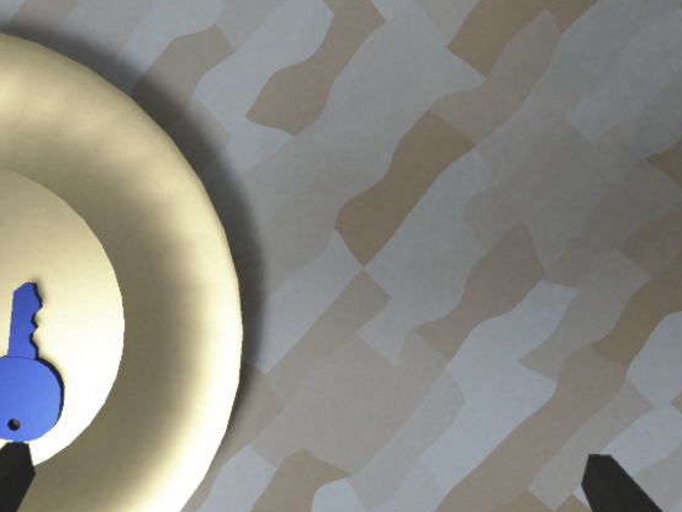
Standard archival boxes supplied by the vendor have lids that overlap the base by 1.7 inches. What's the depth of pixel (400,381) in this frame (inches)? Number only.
8.1
